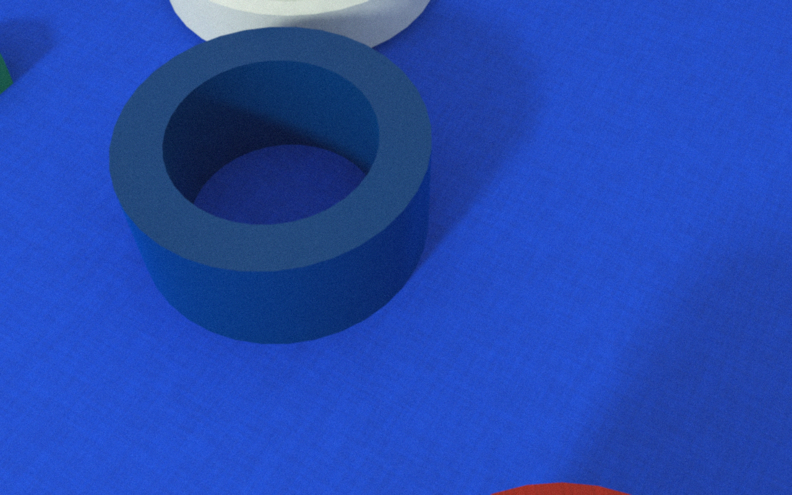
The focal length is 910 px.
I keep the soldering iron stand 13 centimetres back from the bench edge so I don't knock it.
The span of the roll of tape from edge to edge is 10.8 centimetres.
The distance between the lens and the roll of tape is 36.2 centimetres.
